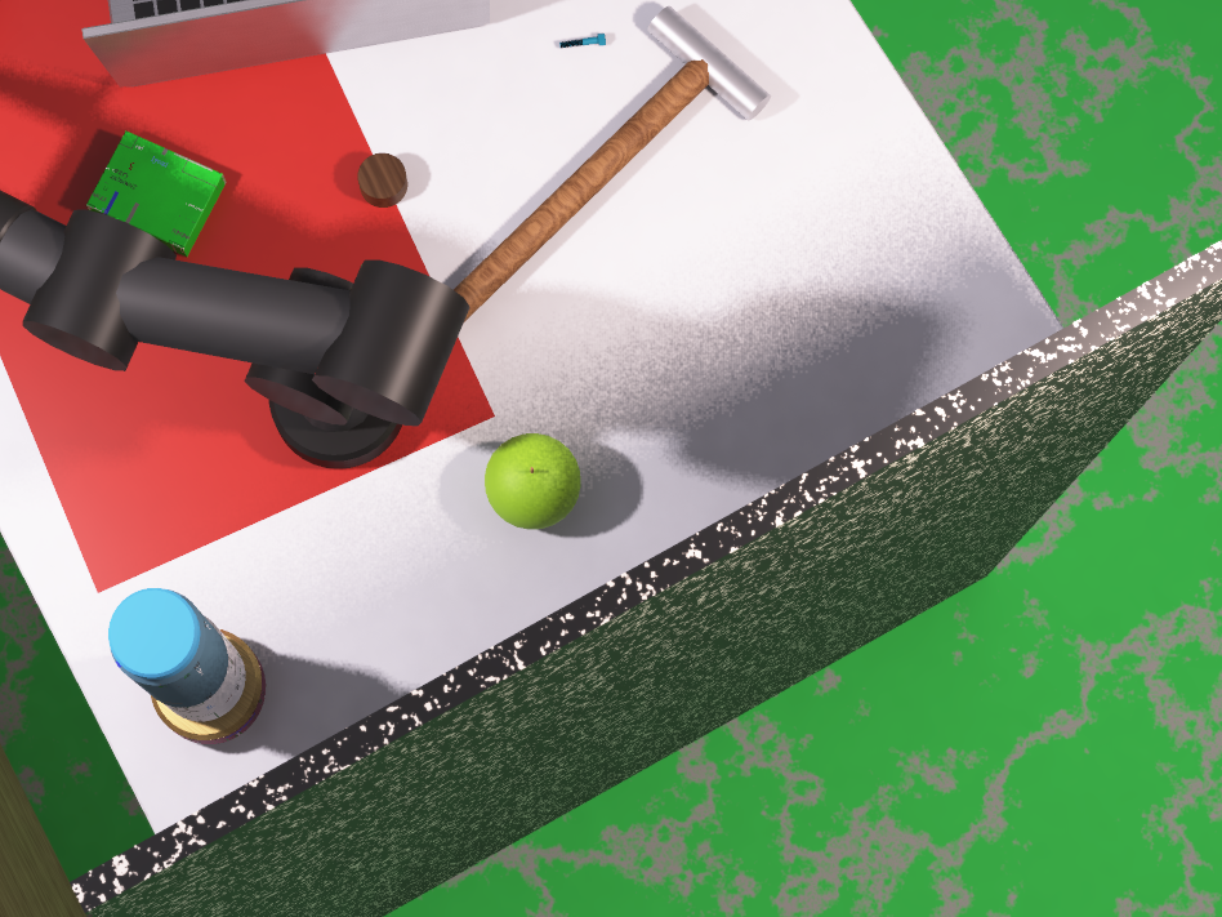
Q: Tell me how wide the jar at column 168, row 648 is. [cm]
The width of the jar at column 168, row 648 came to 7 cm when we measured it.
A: 7 cm
